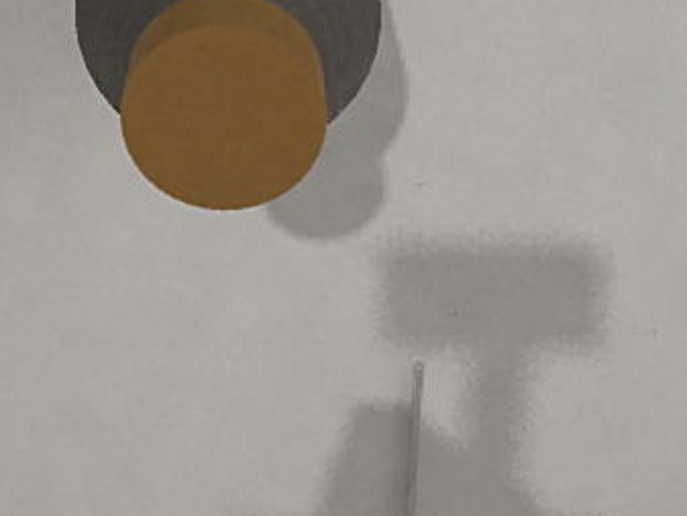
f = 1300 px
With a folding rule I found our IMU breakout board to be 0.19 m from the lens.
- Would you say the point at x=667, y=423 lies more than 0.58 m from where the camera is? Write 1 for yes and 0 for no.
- 0
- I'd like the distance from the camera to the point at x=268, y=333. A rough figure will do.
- Approximately 0.36 m.
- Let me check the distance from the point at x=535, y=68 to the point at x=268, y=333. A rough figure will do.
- approx 0.1 m
